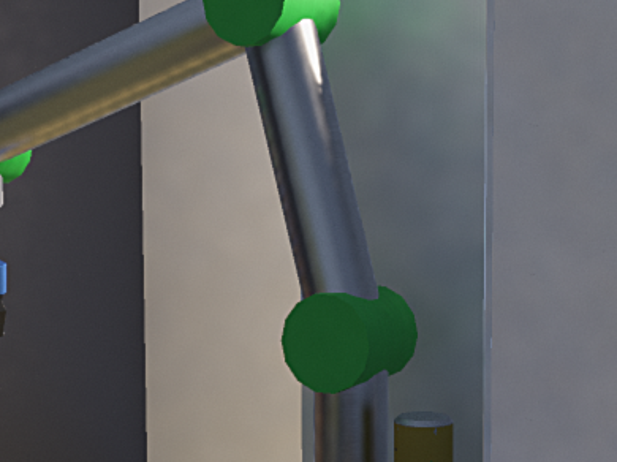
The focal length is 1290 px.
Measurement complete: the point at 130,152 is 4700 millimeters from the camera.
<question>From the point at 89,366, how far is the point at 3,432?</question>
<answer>422 millimeters.</answer>
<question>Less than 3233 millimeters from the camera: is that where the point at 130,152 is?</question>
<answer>Nope.</answer>
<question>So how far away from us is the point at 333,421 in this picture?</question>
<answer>1238 millimeters.</answer>
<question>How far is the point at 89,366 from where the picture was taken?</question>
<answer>4563 millimeters.</answer>
